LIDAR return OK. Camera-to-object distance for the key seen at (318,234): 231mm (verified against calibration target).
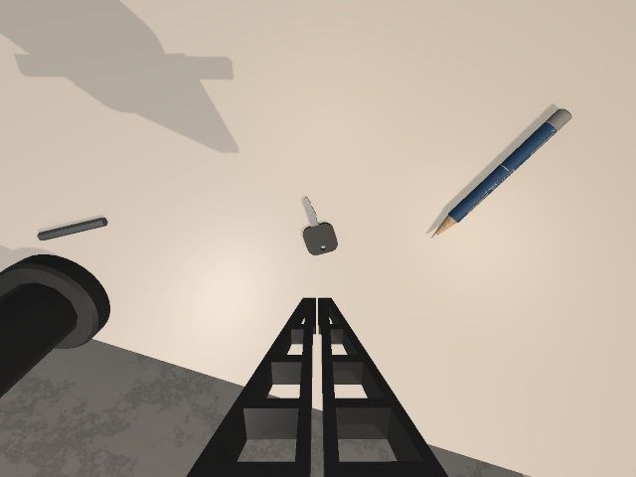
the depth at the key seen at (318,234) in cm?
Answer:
23.1 centimeters
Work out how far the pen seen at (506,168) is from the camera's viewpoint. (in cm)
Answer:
20.3 centimeters
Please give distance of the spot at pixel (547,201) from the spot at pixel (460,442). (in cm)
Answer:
24.9 centimeters
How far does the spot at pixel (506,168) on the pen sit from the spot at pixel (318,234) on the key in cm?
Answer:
12.8 centimeters
